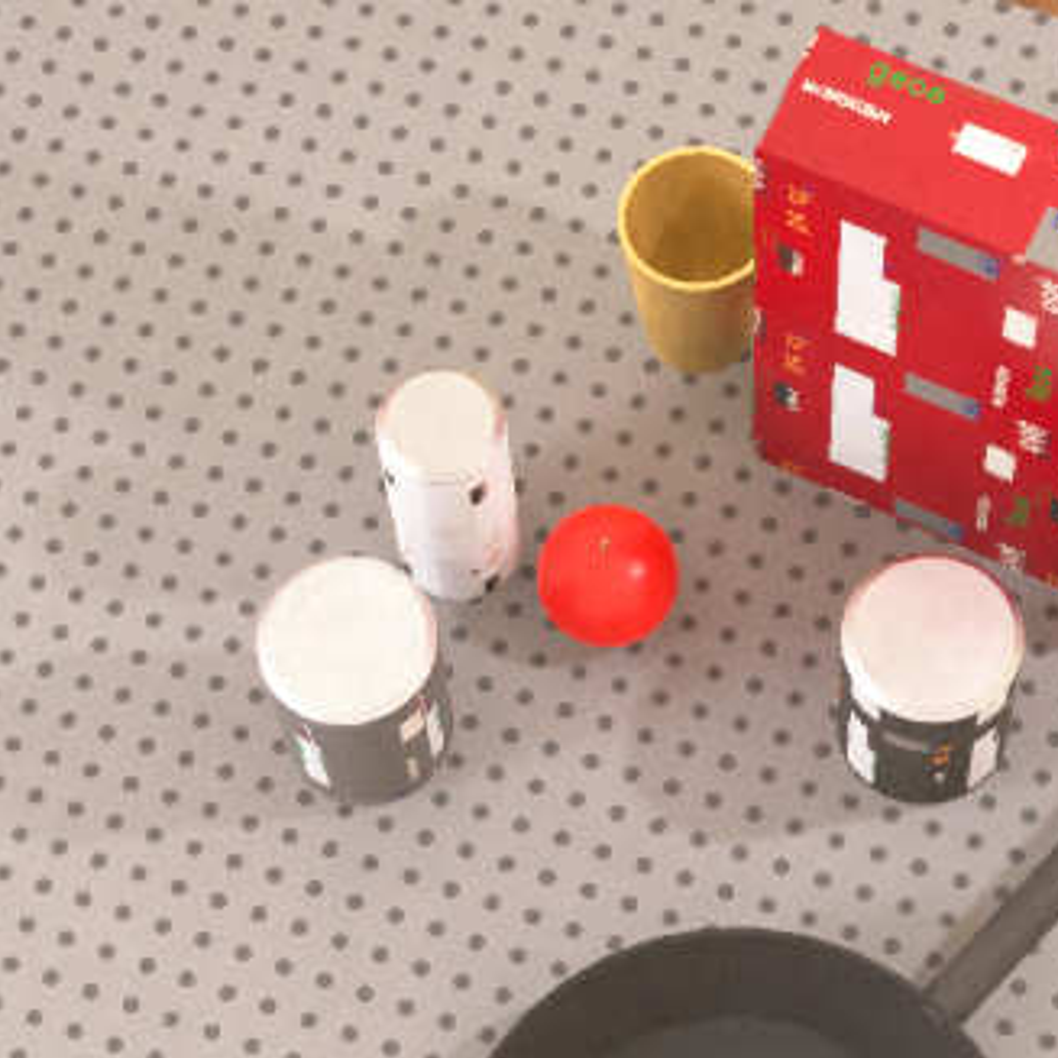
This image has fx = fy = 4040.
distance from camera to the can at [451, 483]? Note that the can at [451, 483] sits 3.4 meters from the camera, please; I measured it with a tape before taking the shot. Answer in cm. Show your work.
Depth ~ 340.0 cm (your figure)
There's nothing to calculate: the depth is 340.0 cm.
